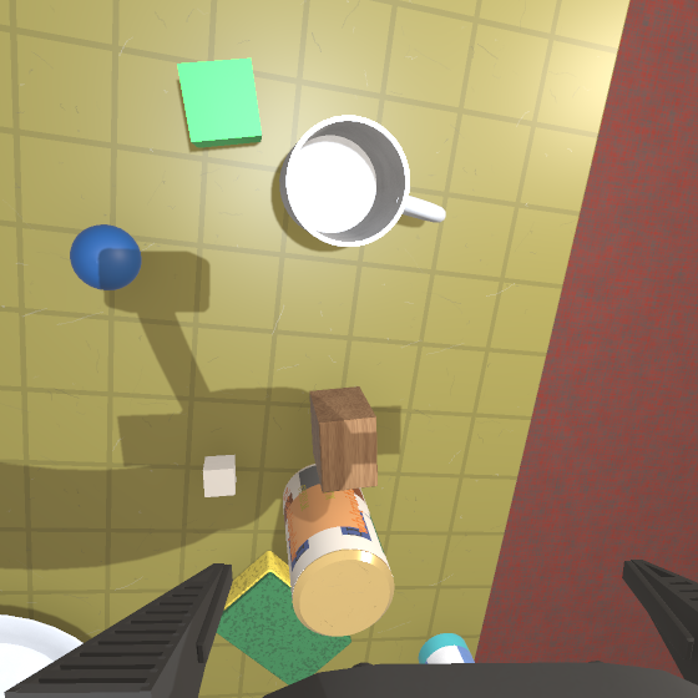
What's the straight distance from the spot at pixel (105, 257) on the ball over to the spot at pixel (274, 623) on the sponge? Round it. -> About 0.32 m.
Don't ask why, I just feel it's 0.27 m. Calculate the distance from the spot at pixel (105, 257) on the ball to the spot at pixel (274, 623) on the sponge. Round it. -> About 0.32 m.
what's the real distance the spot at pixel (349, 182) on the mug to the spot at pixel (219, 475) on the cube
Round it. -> About 0.24 m.
